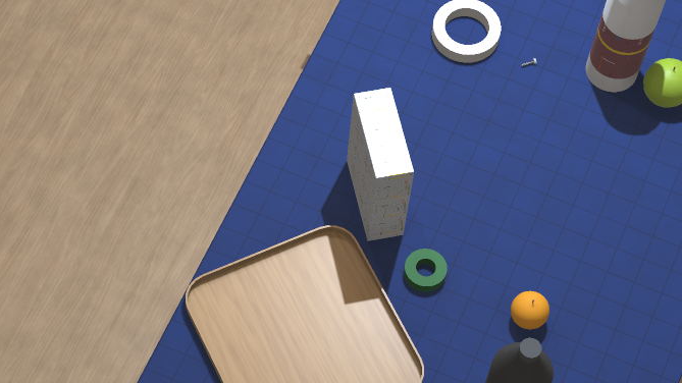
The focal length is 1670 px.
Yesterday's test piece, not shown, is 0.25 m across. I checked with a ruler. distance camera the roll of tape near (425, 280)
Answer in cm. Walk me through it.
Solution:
Physical size ~ 6.8 cm
Edge pixels: (404, 269), (447, 269)
Size in pixels = 447 - 404 = 43 px
Depth = focal length * physical size / size in pixels = 1670 * 6.8 / 43 = 264.1 cm
